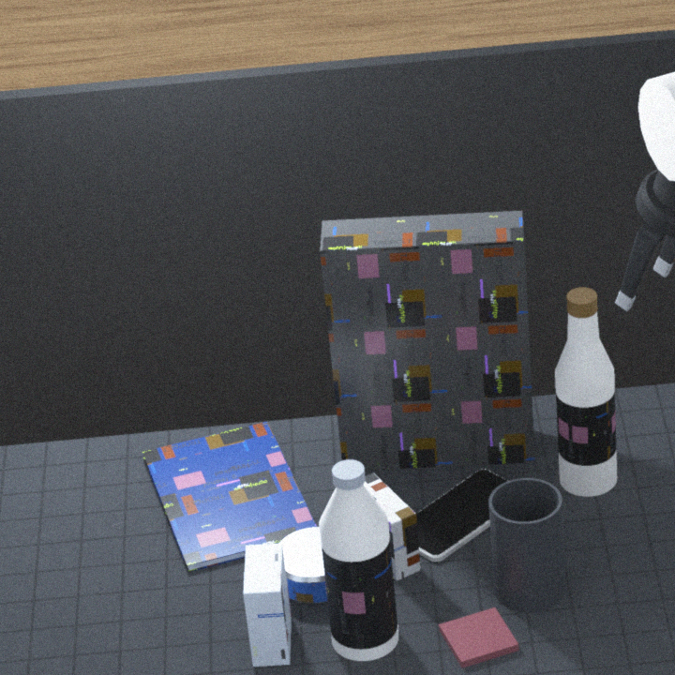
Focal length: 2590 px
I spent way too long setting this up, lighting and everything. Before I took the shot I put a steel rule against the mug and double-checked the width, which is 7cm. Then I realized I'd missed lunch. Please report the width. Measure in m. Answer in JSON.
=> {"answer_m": 0.07}
